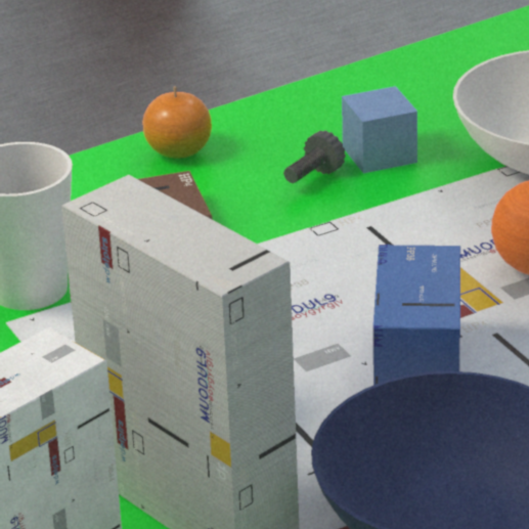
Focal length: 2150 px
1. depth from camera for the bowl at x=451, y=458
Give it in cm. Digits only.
156
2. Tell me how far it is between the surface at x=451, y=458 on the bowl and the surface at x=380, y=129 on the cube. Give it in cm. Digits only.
45
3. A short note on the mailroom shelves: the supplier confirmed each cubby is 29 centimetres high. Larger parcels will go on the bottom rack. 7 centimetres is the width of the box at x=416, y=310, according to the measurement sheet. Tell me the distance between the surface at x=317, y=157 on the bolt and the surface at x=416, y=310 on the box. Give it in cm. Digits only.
37
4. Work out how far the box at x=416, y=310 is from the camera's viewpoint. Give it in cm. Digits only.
176
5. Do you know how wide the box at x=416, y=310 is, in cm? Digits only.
7
